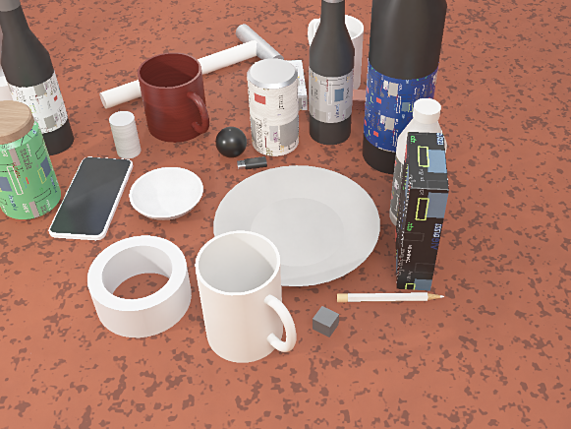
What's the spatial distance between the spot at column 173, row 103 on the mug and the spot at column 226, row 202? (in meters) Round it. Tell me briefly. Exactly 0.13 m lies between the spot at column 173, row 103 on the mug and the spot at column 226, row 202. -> 0.13 m, as you mentioned.
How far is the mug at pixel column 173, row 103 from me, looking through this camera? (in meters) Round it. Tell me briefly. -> 0.76 m from the camera.
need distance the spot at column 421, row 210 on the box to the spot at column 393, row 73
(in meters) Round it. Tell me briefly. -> Straight line: 0.16 m.
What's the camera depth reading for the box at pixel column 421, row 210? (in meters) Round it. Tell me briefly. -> The depth is 0.57 m.
